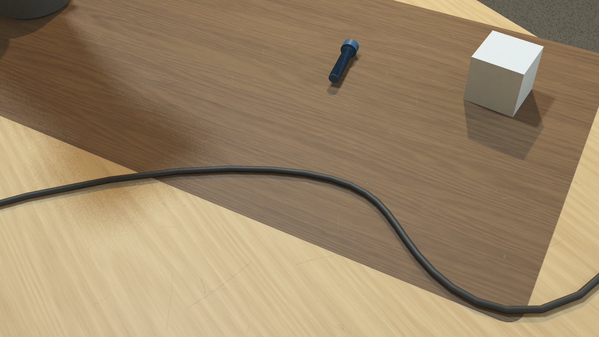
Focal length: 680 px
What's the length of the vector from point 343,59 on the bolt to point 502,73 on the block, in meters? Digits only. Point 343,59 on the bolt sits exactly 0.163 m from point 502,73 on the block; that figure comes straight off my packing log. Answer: 0.163
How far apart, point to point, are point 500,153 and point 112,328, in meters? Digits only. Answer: 0.369
